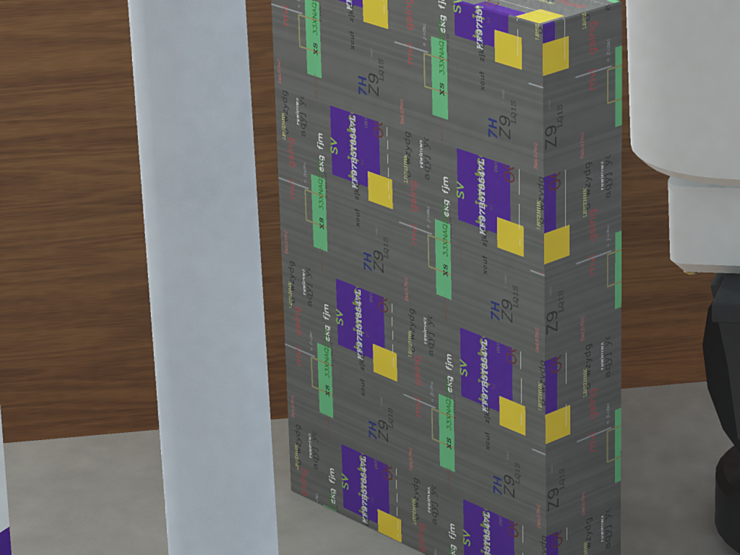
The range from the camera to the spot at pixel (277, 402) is 189.9 cm.
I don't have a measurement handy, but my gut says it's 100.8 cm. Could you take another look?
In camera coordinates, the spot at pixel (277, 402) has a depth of 189.9 cm.
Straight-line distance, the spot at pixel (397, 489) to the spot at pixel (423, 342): 9.4 cm.
